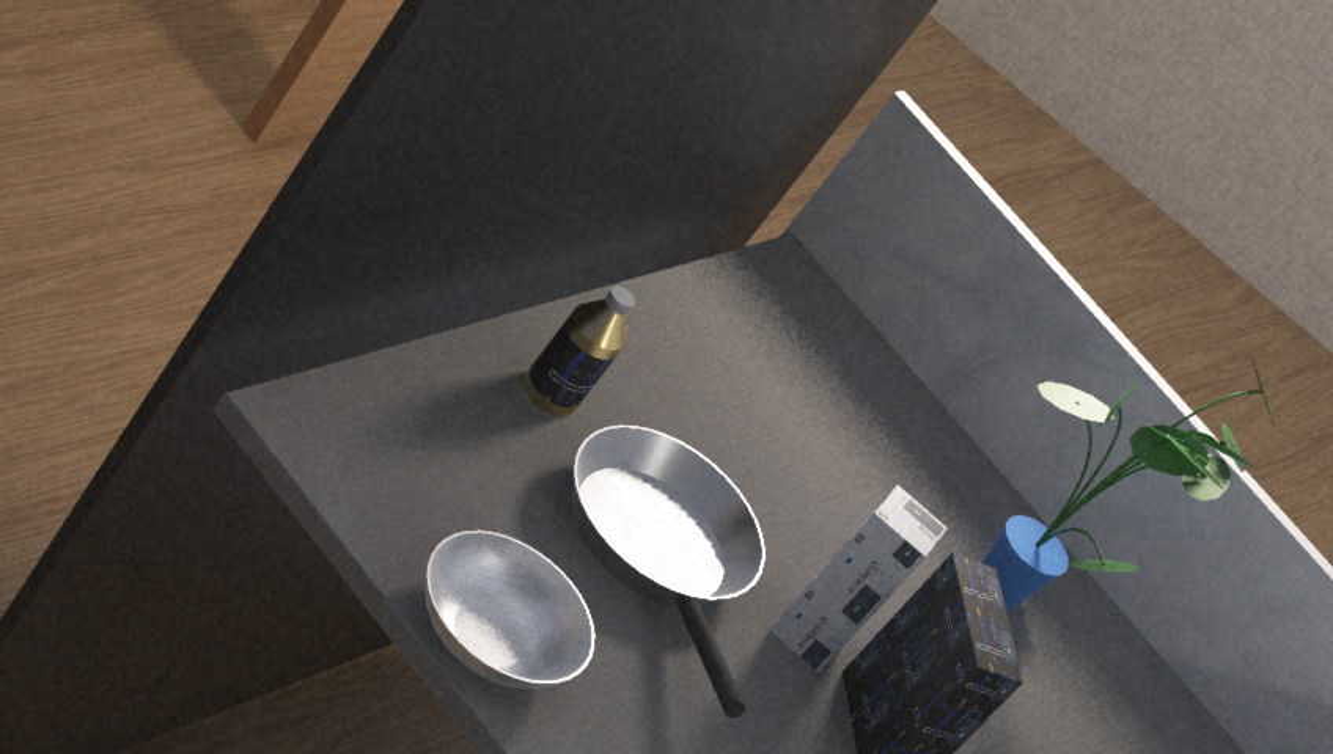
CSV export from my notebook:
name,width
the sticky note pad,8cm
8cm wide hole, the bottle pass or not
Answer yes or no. Yes
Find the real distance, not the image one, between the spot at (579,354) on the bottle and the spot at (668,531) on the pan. 22cm
